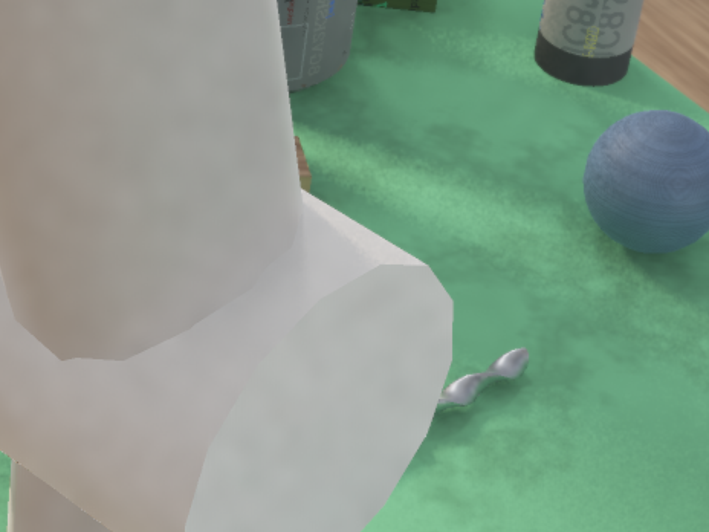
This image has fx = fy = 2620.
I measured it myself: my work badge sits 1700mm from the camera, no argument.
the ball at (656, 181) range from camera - 1018mm
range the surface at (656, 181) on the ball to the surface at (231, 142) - 447mm
